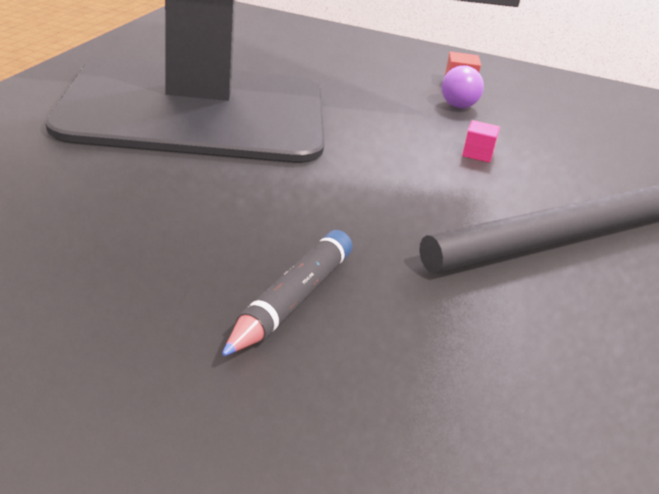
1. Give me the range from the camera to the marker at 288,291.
About 41.7 cm from the camera.
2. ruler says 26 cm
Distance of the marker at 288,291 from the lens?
Depth: 26 cm.
